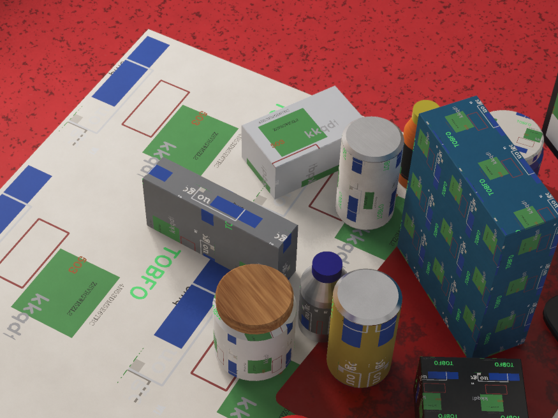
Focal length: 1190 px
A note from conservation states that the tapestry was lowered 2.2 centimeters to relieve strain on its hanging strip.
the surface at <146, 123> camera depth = 143.9 centimeters.
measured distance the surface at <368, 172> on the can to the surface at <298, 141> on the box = 12 centimeters.
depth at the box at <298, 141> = 134.9 centimeters.
